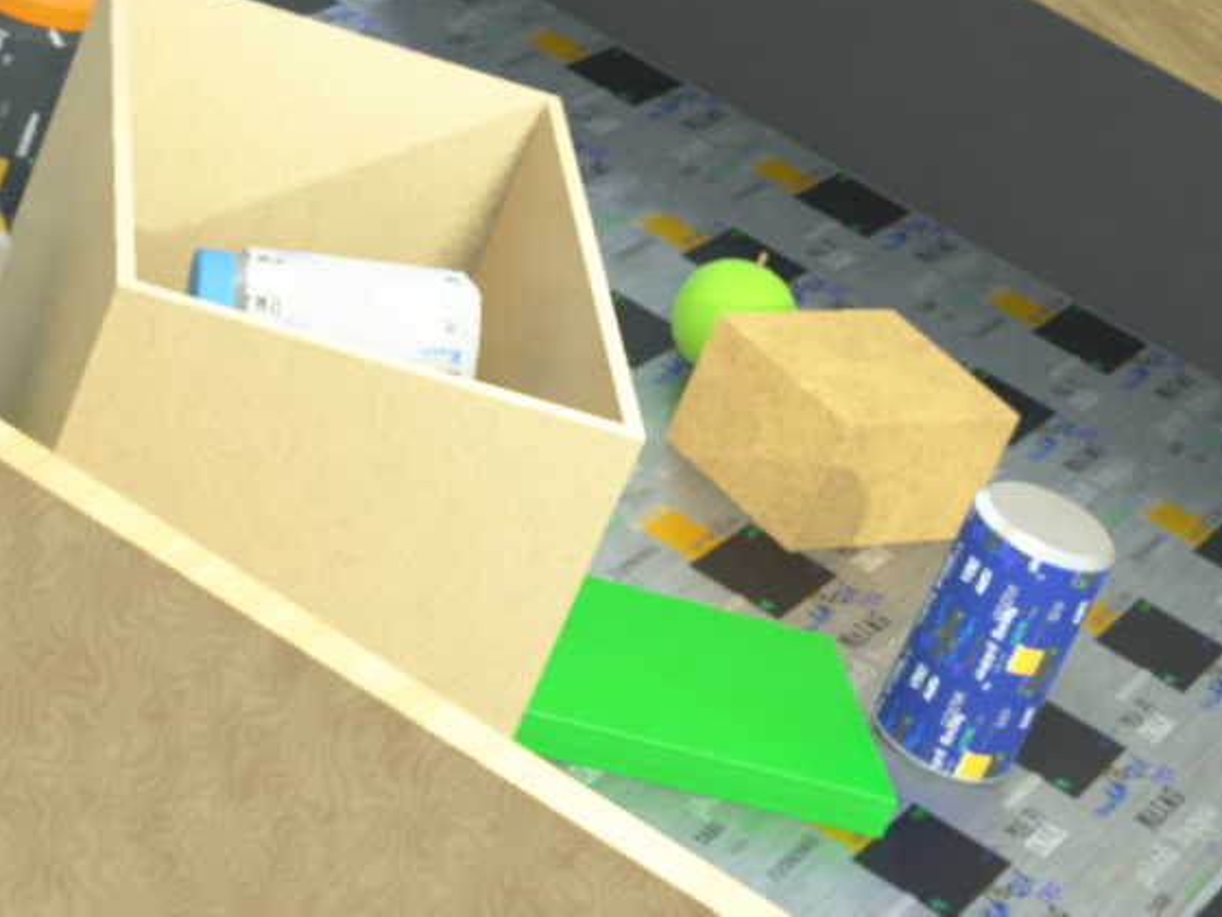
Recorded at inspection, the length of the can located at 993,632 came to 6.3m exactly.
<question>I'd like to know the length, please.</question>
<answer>6.3m can't be right. It looks like about 0.13m.</answer>
